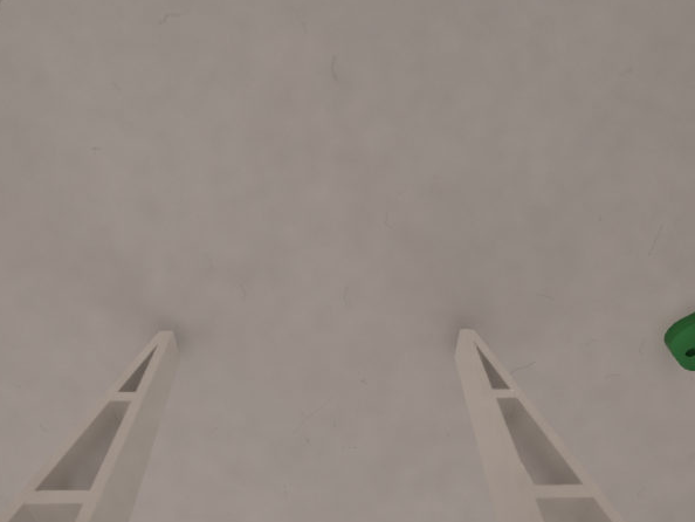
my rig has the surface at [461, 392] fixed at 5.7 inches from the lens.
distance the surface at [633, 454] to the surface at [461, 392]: 2.8 inches
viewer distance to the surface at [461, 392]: 5.7 inches
